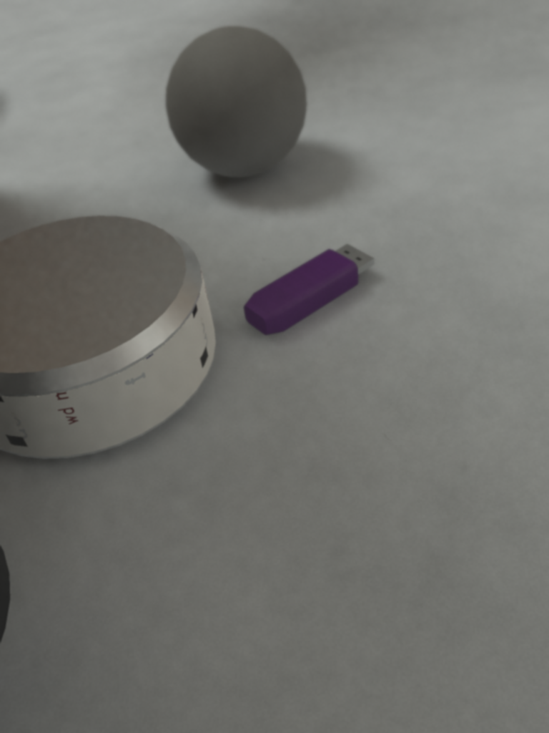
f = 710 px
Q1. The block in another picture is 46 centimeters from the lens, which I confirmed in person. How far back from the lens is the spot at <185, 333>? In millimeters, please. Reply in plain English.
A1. The spot at <185, 333> is at a depth of 205 millimetres.

